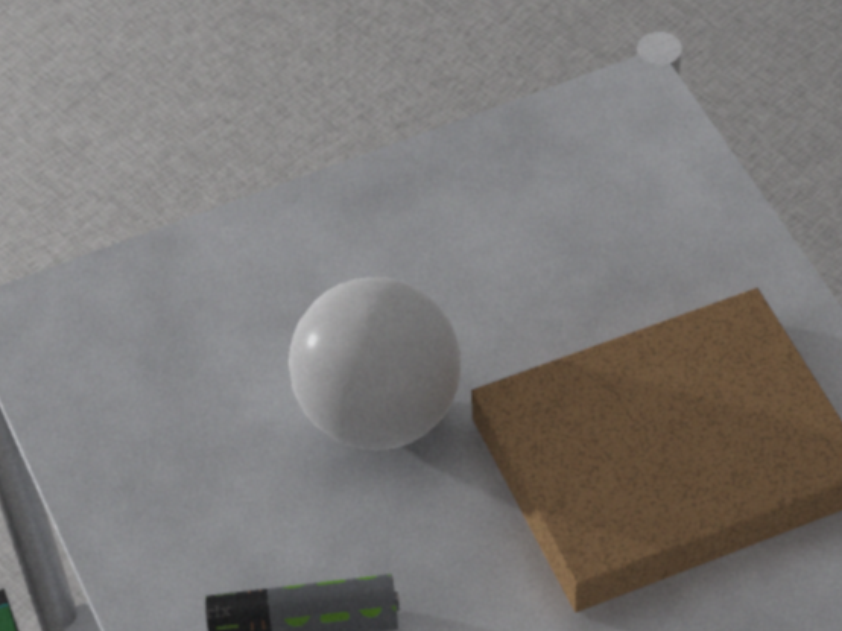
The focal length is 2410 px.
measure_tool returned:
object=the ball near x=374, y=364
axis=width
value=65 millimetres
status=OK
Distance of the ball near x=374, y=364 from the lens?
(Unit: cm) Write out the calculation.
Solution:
Real size = 6.5 cm, as given
Endpoints: (289, 363), (461, 363)
Size in the image = 461 - 289 = 172 px
Distance from the camera = focal length * real size / size in the image = 2410 * 6.5 / 172 = 91.1 cm
